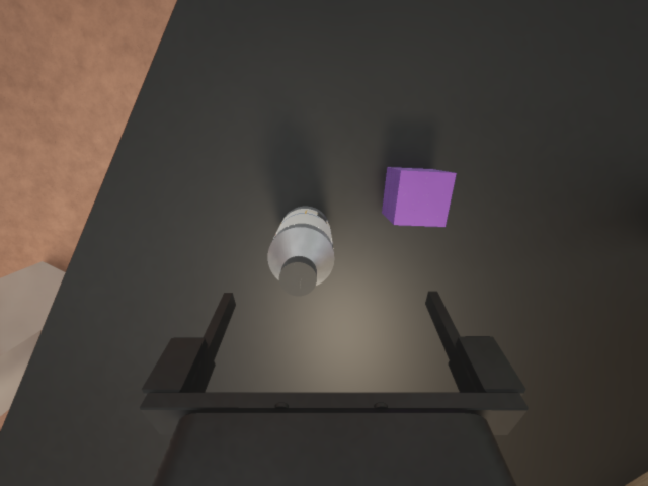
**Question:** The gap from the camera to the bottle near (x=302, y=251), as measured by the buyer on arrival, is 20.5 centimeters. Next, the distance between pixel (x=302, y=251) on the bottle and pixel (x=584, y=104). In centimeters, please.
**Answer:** 33 centimeters

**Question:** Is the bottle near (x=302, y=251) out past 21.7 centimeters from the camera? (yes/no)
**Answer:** No.

